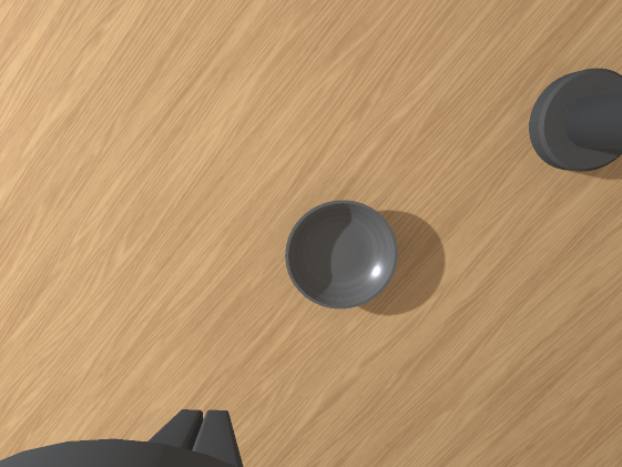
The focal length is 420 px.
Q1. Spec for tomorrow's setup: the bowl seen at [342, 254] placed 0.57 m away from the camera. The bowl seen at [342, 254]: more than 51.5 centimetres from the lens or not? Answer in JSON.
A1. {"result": false}

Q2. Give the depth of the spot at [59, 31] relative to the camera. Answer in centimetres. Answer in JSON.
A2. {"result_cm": 37.8}

